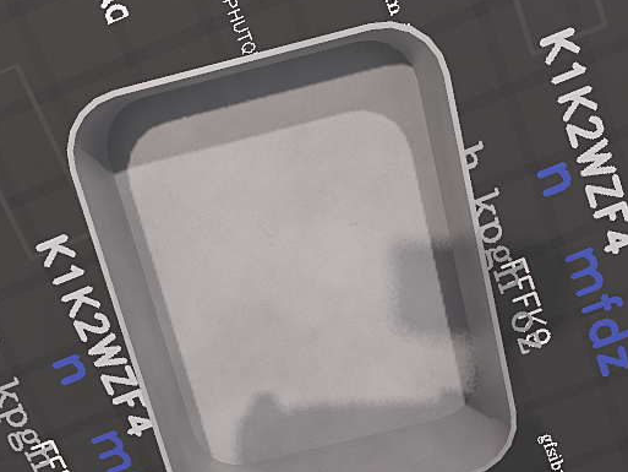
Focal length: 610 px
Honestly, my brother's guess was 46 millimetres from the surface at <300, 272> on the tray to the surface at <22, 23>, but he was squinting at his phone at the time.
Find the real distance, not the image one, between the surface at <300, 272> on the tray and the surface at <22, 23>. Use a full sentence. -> In the real scene, the surface at <300, 272> on the tray and the surface at <22, 23> are separated by 157 millimetres, point to point.
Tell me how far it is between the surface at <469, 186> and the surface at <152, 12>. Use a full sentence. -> Measured in 3D, the distance from the surface at <469, 186> to the surface at <152, 12> is 146 millimetres.
